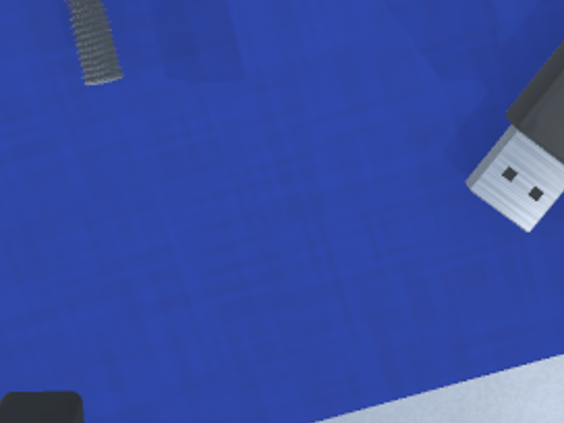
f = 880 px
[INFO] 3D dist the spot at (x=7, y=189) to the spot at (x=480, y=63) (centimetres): 8
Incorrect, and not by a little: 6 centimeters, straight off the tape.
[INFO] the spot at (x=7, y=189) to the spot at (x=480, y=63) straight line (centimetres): 6
